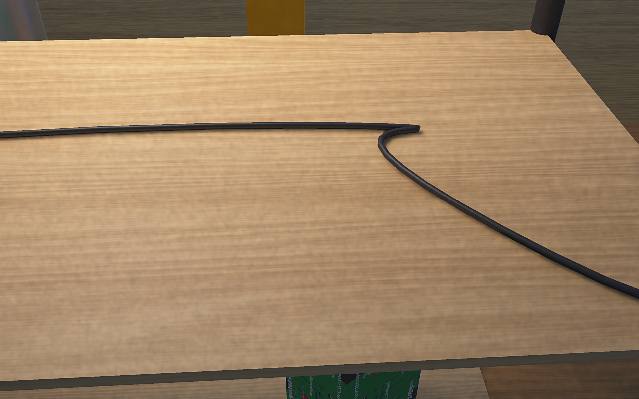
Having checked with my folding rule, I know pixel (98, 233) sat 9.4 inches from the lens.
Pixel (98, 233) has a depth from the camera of 9.4 inches.
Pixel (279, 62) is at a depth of 13.9 inches.
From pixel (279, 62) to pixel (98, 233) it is 6.2 inches.
